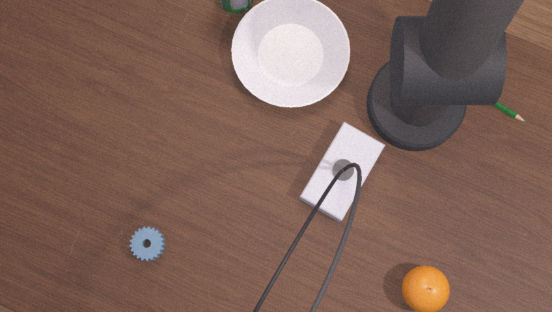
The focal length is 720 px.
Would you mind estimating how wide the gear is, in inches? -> 1.8 in.
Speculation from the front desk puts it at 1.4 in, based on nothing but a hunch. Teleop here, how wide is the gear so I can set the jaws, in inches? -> 1.8 in.
